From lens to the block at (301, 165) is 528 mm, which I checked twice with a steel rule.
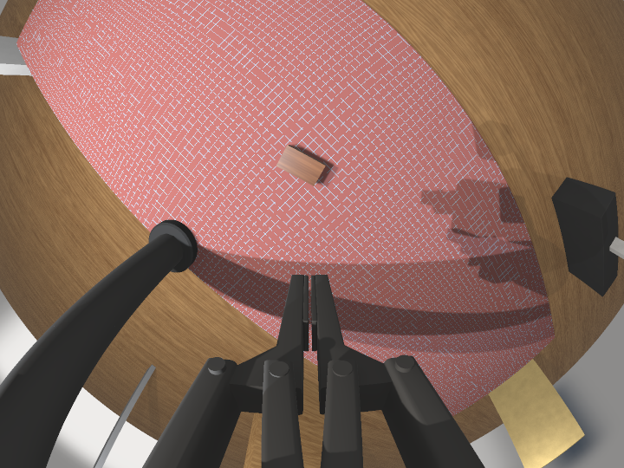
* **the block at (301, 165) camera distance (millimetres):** 528
